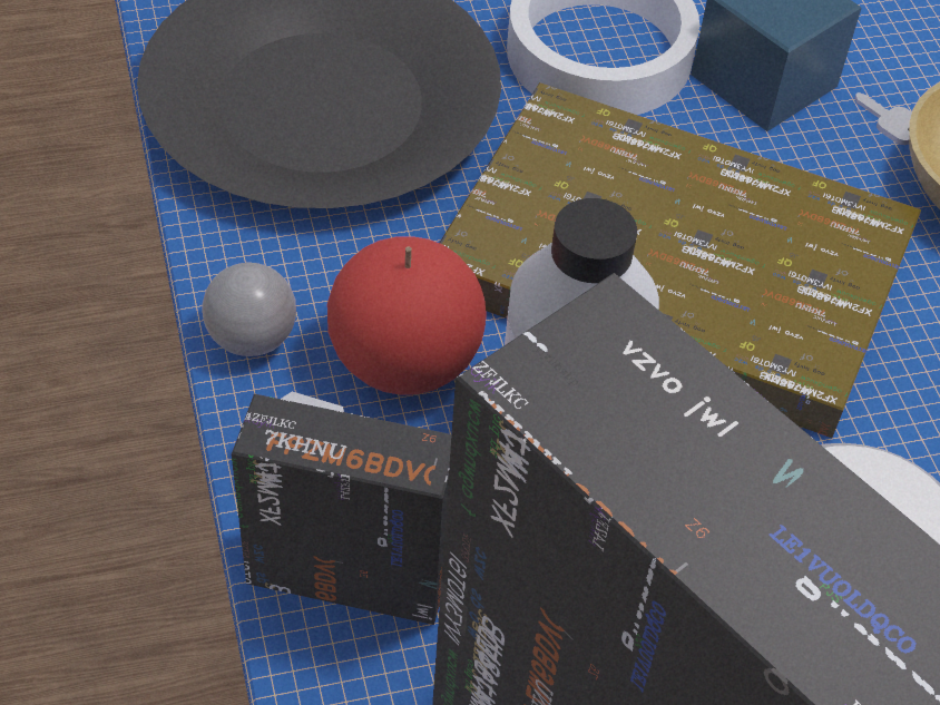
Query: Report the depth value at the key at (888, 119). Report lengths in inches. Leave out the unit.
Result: 31.6
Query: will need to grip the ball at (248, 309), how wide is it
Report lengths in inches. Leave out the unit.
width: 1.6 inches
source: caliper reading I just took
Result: 1.6
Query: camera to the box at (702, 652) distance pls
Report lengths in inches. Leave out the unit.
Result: 17.2
